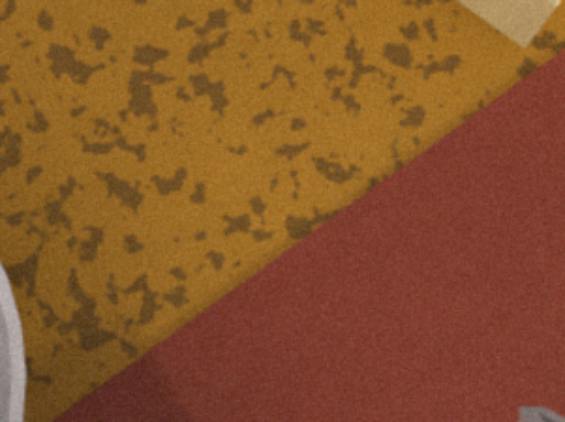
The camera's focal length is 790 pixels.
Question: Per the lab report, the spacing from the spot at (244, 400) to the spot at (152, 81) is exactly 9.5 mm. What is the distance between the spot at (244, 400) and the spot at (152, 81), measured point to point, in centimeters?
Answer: 9.5 mm can't be right. It looks like about 9.5cm.

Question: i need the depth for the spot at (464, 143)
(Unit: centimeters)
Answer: 22.5cm

